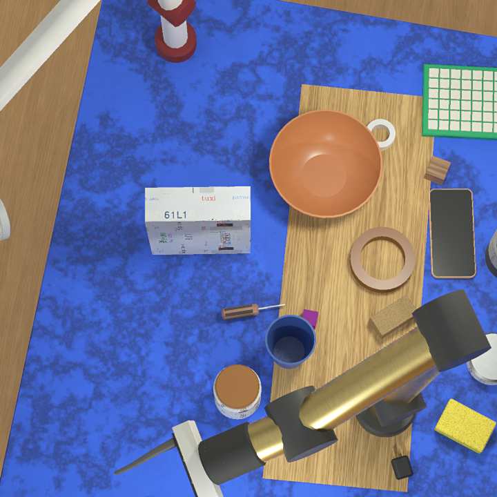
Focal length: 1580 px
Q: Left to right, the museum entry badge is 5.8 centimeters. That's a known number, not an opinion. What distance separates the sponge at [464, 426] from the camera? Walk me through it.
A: Real size ≈ 5.8 cm
Edges: (456, 442), (473, 411)
Size in the image = √((473 − 456)² + (442 − 411)²) = 35 px
Distance = focal length × real size / size in the image = 1580 × 5.8 / 35 = 261.8 cm
